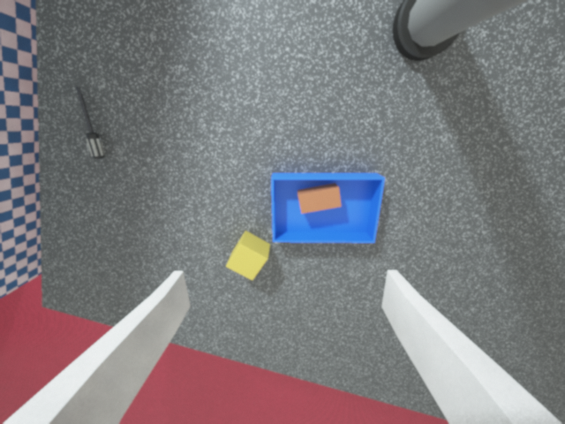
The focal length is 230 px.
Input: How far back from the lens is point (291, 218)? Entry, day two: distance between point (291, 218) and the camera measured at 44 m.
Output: It looks closer to 43.6 cm, so I'd double-check that 44 m.
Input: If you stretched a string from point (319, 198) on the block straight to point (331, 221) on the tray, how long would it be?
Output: About 7.3 cm, straight-line.
